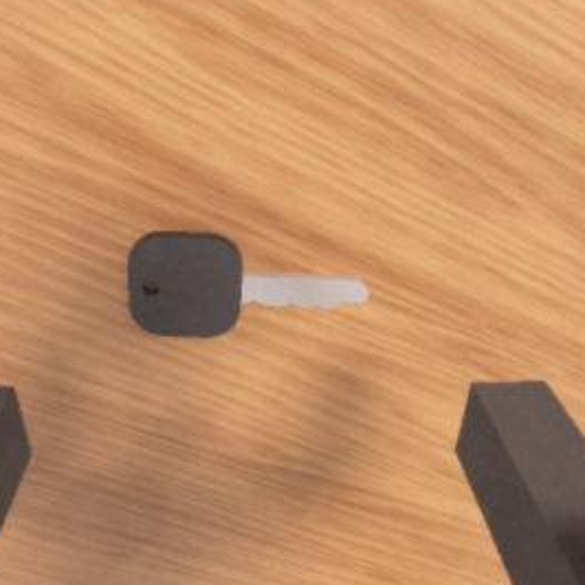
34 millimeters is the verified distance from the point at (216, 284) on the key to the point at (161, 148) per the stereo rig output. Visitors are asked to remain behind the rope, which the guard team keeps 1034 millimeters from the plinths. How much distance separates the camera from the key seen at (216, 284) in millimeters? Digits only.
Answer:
149
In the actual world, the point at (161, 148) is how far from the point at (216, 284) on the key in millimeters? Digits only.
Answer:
34
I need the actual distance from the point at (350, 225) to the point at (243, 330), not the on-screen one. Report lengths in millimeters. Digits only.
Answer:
39
